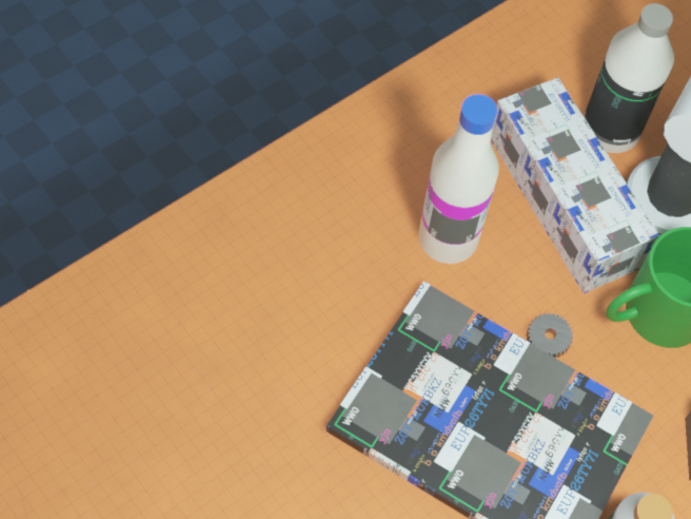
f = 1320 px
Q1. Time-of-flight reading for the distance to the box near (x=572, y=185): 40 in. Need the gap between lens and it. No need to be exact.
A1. 40 in

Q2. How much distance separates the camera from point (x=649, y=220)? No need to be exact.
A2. 40 in

